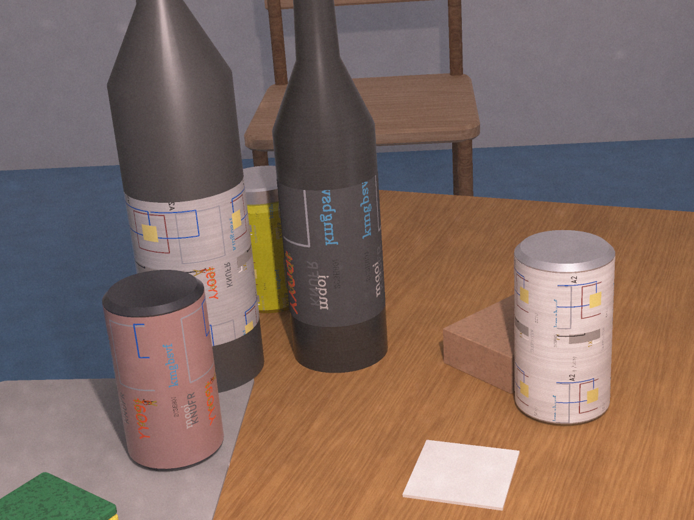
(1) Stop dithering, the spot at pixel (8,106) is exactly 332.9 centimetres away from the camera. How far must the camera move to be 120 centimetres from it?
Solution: Going by the figure you gave, it's 212.9 centimetres.
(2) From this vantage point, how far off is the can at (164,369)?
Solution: It's 67 centimetres away.
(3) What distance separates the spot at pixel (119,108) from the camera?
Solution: It's 72.1 centimetres away.
